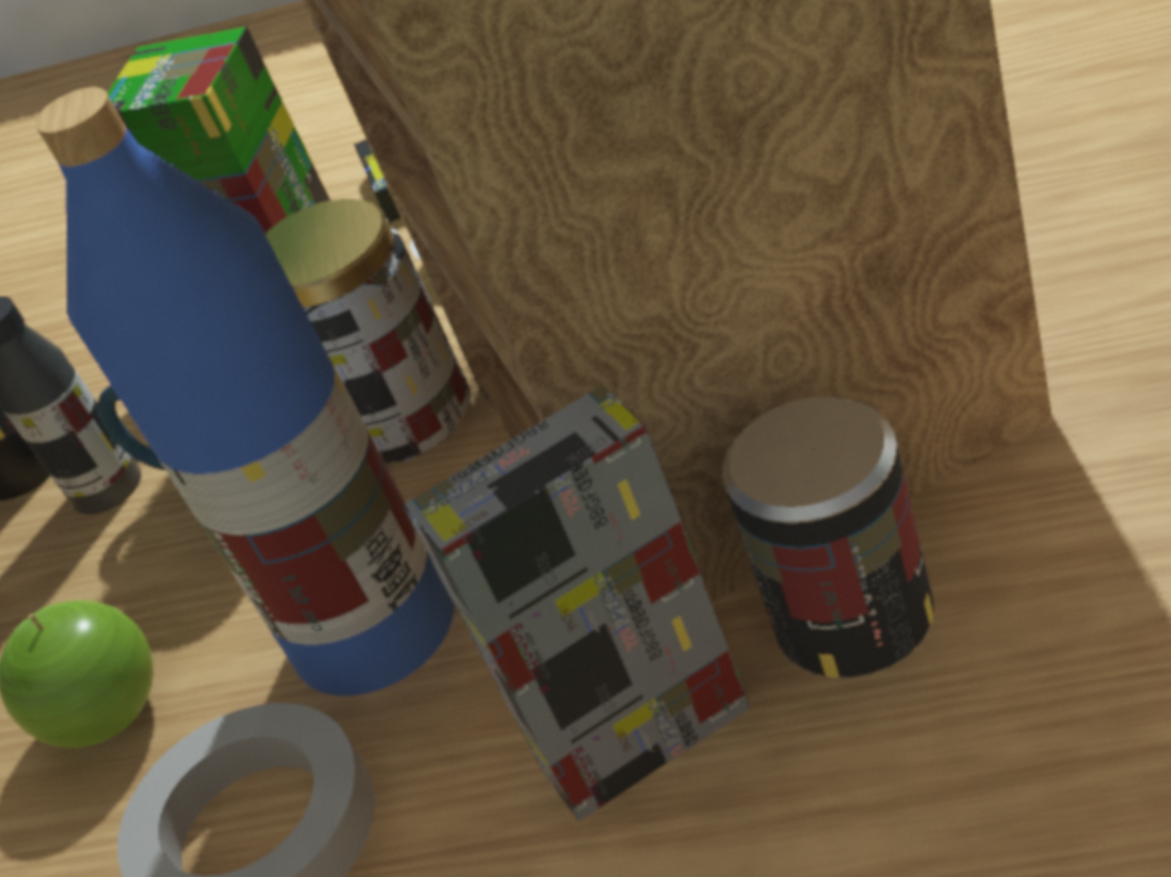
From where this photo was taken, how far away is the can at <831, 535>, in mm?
Maybe 691 millimeters.
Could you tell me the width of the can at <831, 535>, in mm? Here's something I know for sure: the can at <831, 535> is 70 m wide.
About 70 millimeters, going by the photo. Is 70 m a typo?
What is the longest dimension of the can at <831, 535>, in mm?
126 millimeters end to end.
